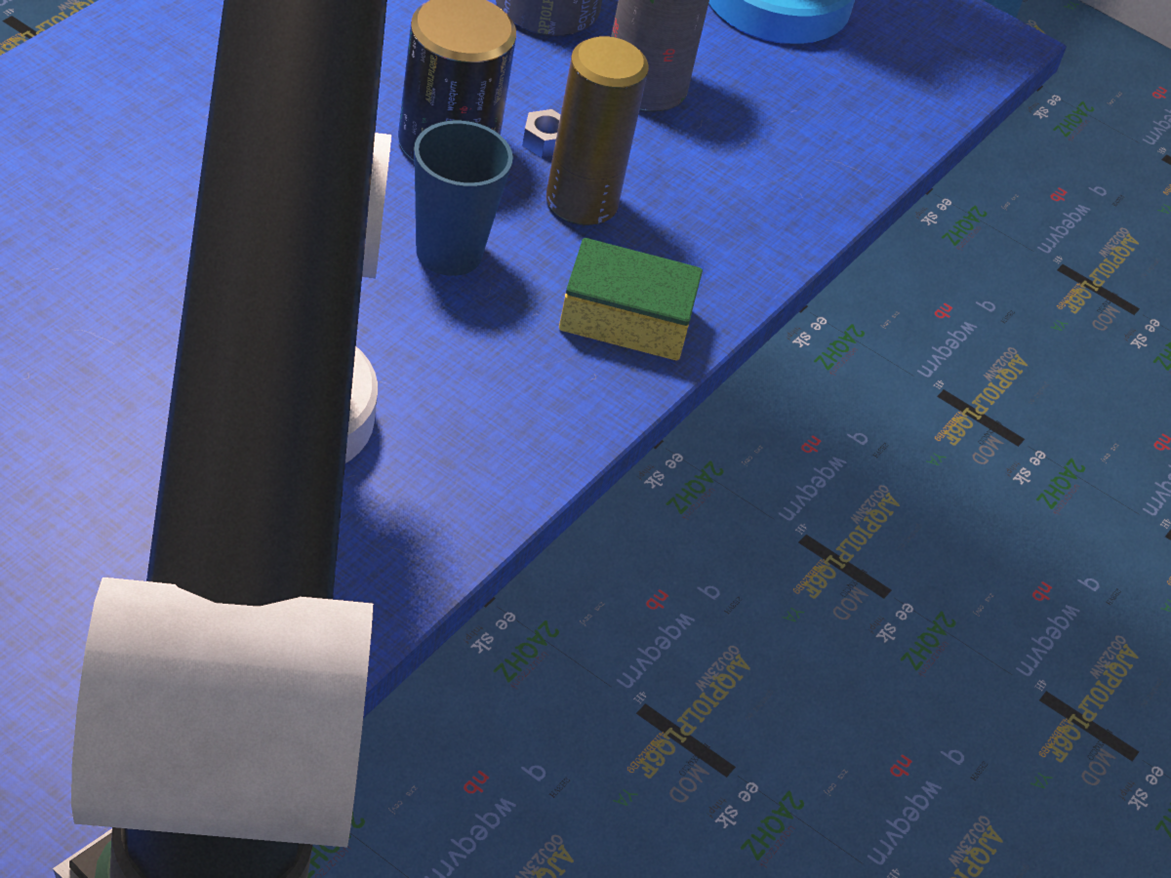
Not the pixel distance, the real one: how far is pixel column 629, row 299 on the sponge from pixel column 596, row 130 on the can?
0.12 m
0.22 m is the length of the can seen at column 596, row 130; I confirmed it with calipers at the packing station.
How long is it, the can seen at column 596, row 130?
0.22 m
